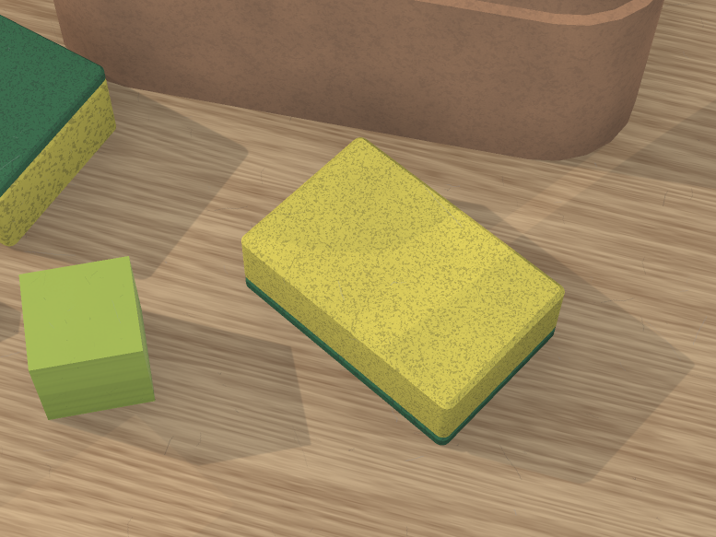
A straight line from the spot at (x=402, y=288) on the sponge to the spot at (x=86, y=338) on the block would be 11.6 cm long.
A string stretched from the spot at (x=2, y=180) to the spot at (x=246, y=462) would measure 14.2 cm.
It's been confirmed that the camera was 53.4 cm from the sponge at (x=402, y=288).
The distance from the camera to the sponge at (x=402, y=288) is 53.4 cm.
